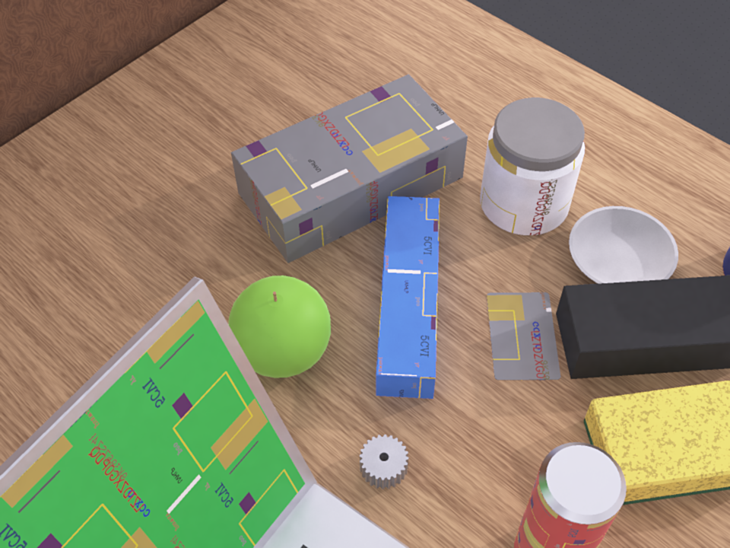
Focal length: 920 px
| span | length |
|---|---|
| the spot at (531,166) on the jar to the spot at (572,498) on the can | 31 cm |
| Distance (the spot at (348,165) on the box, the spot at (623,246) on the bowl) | 25.8 cm |
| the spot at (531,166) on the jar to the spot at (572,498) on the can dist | 31 cm |
